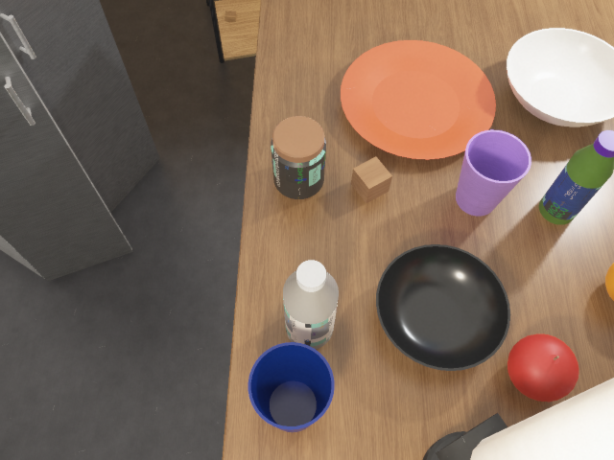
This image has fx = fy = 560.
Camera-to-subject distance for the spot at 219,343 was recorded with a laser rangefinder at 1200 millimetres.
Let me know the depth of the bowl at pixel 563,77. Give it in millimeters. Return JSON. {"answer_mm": 697}
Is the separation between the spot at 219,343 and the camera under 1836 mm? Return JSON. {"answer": true}
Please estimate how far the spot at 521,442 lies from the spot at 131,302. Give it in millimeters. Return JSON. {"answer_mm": 1079}
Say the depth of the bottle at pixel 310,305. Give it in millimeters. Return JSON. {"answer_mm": 448}
